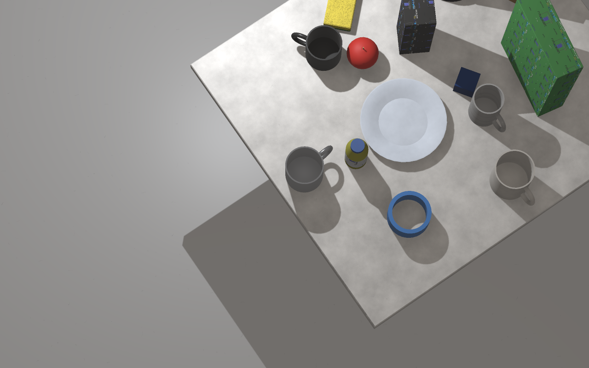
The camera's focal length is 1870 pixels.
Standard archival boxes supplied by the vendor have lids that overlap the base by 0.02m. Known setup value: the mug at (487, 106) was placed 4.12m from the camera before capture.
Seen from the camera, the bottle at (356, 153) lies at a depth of 4m.
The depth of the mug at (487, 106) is 4.12m.
